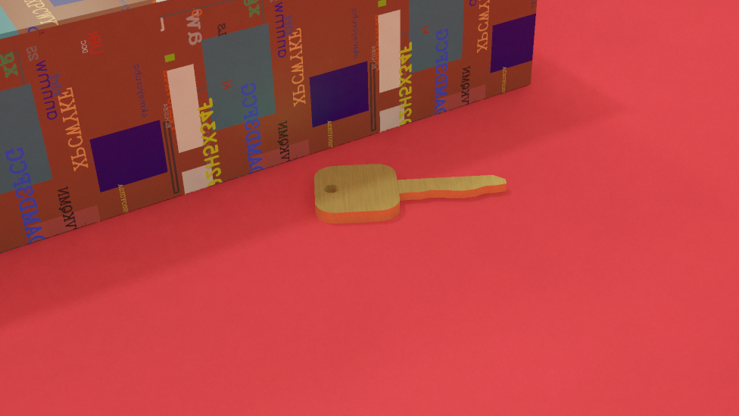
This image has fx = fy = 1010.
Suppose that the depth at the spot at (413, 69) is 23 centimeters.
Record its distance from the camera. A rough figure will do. 23 centimeters
